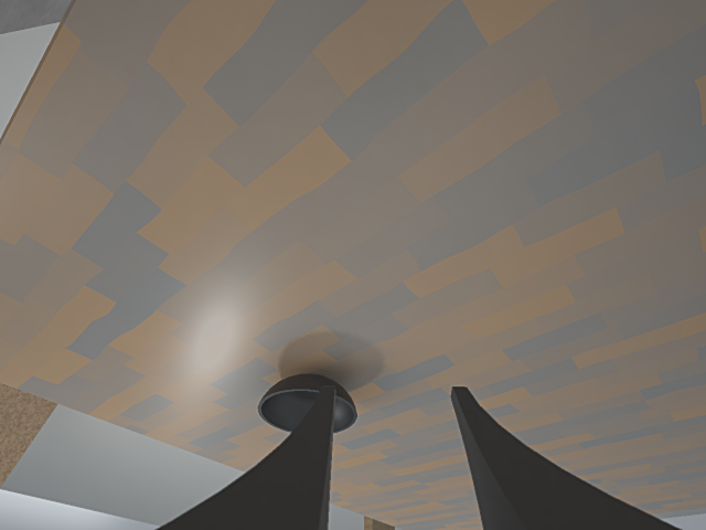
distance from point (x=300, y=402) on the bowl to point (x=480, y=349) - 18.5 centimetres
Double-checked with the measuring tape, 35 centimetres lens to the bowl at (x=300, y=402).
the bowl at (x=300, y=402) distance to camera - 35 centimetres
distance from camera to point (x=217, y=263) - 23.5 centimetres
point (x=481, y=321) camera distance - 26.8 centimetres
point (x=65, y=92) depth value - 16.4 centimetres
